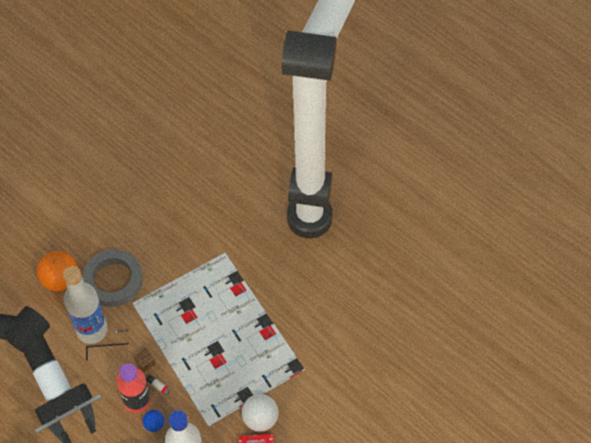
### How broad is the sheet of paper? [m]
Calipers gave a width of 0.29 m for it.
0.29 m

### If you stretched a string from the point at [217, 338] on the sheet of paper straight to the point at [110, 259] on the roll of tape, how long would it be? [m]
around 0.38 m

